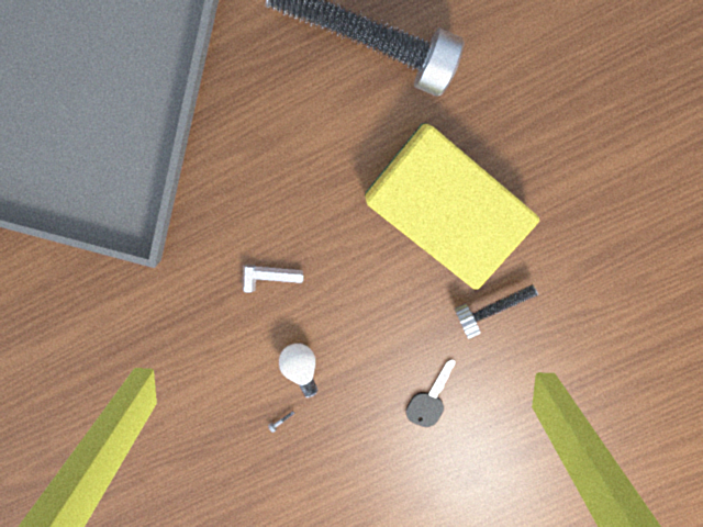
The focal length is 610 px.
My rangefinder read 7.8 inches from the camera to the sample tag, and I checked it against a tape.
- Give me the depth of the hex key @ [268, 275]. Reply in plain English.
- About 17 inches.
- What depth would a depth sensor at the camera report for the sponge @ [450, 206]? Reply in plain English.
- Close to 16 inches.
